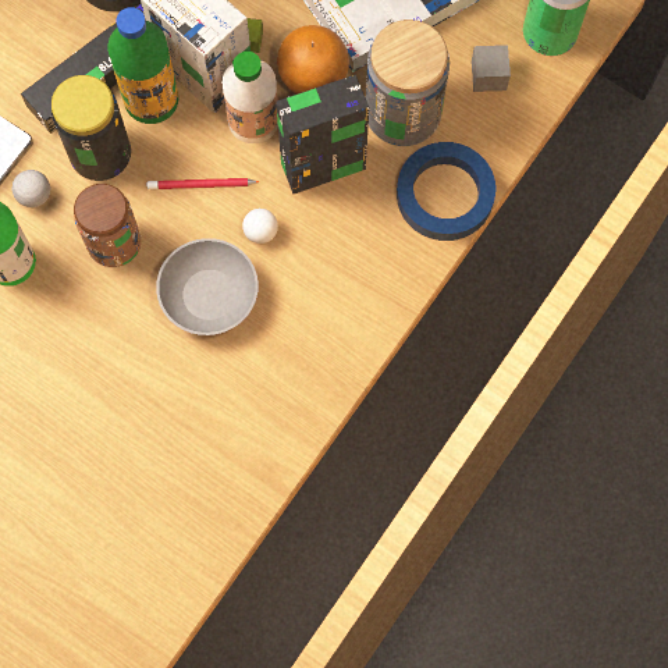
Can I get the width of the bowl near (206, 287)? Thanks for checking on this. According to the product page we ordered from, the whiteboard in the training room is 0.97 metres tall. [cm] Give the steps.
Distance: about 170.1 cm
Opposite edges: (172, 321), (241, 252)
Size in pixels = sqrt((241 - 172)^2 + (321 - 252)^2) = 98 px
Focal length: about 1530 px
Real size = distance * size in pixels / focal length = 170.1 * 98 / 1530 = 10.9 cm
